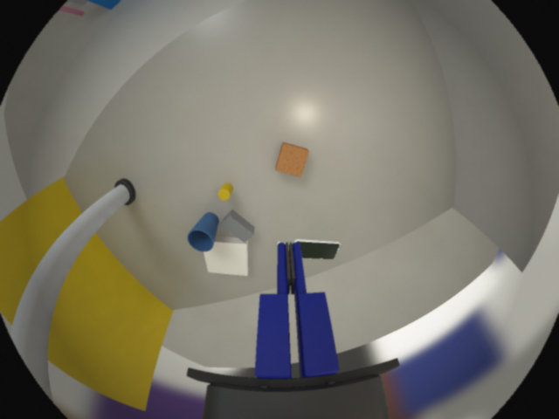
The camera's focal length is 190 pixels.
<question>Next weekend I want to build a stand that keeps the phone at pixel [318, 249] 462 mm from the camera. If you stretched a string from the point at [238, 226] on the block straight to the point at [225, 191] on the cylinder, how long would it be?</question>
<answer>108 mm</answer>
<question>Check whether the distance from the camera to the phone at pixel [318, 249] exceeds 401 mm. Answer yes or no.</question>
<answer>yes</answer>
